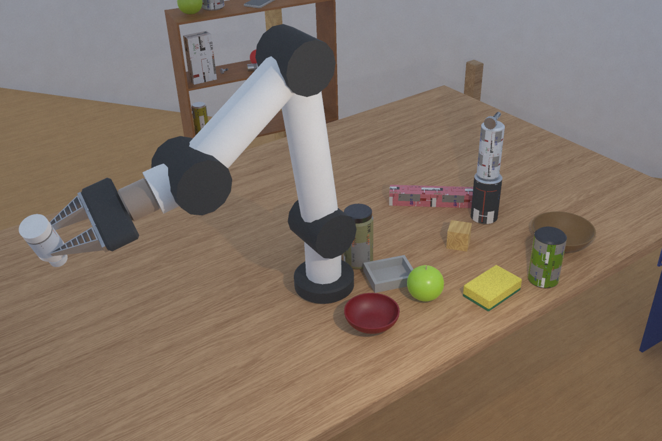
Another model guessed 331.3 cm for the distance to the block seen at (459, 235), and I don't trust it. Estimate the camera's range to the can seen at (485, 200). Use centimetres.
approximately 170.8 cm
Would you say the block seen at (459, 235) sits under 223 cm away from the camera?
yes
